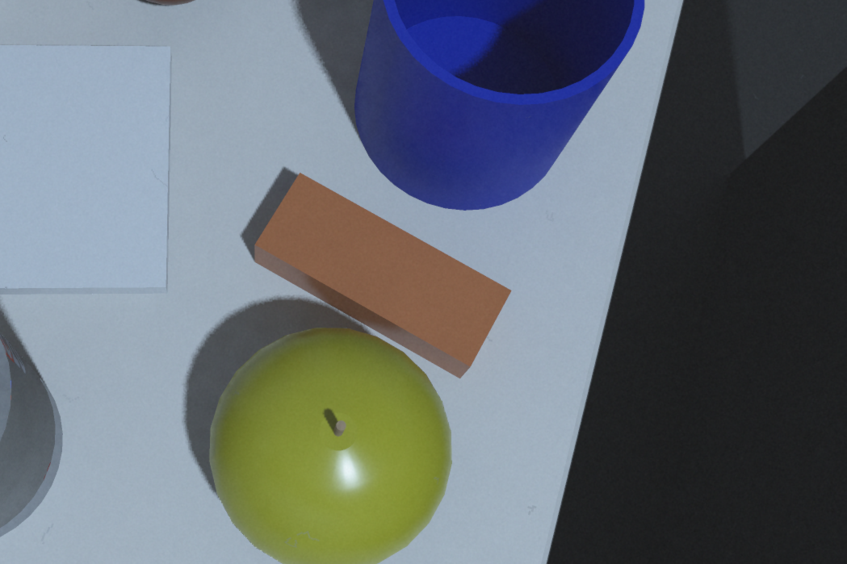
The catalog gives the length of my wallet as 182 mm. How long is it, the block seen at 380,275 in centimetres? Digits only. 7.6
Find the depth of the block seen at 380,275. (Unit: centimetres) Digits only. 36.4
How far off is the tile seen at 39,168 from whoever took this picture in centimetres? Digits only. 38
